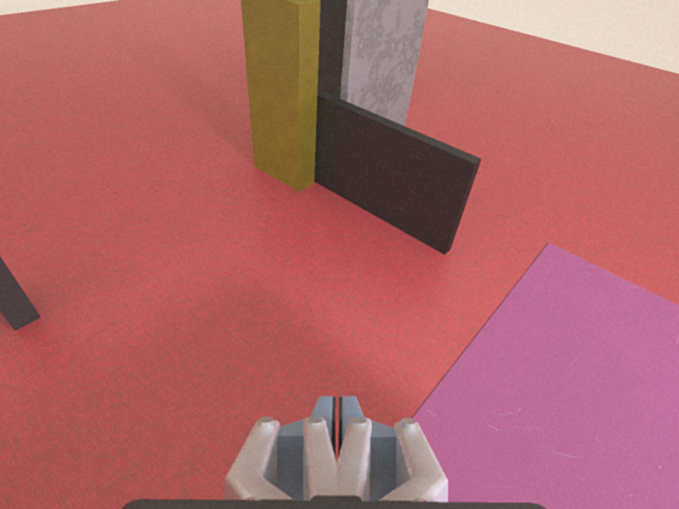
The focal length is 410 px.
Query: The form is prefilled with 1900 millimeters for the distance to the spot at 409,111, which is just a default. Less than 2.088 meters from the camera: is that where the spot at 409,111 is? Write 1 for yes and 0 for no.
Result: 0
